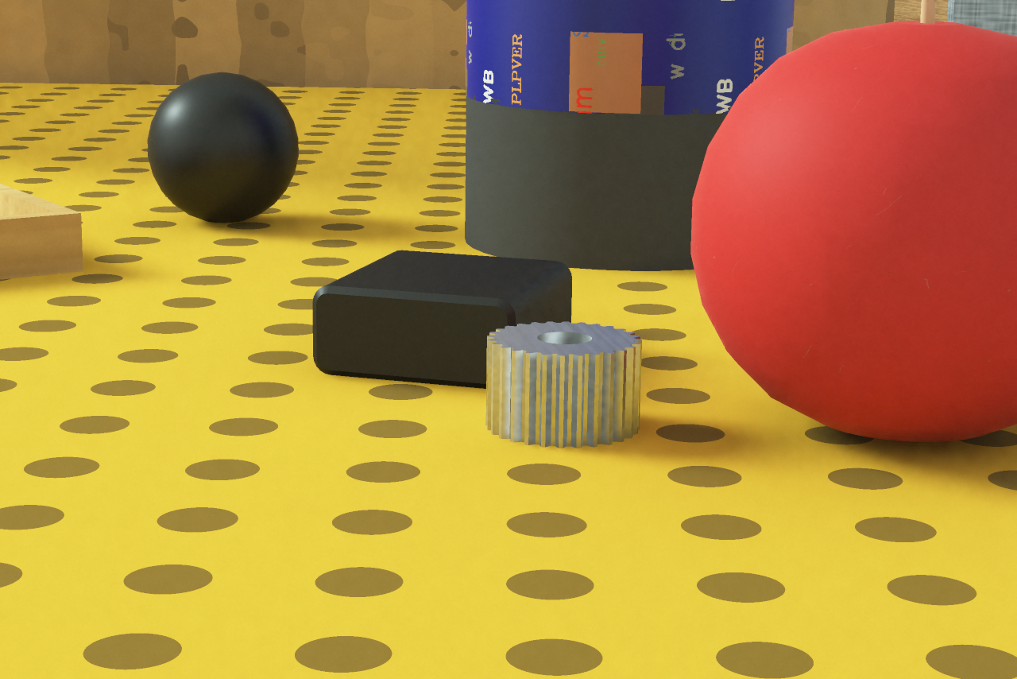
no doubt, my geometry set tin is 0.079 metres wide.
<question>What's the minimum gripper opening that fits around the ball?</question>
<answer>0.042 metres</answer>
